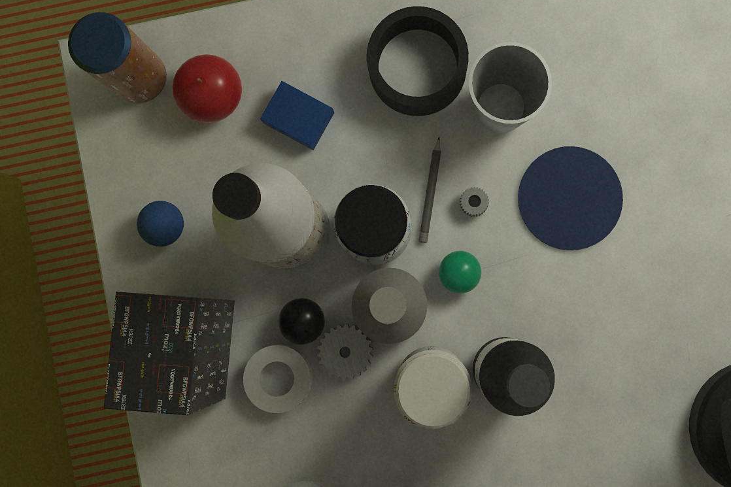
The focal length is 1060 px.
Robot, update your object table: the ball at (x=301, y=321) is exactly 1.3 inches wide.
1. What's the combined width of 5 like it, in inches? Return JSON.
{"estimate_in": 6.5}
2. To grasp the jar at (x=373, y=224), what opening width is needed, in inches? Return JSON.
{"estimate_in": 2}
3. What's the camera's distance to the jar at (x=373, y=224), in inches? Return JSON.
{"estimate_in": 28.1}
